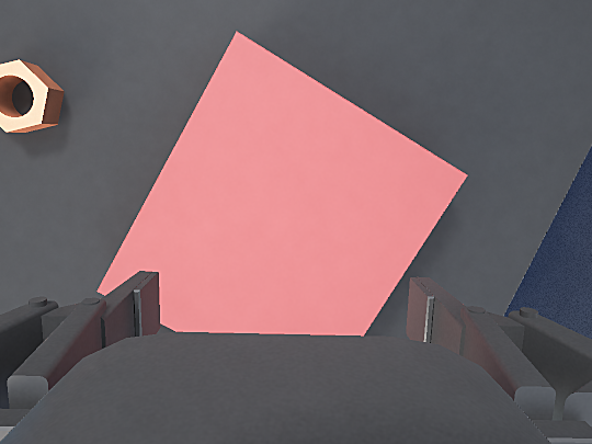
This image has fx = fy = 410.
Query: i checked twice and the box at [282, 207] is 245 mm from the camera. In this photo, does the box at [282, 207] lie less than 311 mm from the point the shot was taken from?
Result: yep
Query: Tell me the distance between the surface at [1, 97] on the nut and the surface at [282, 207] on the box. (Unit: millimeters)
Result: 190 mm
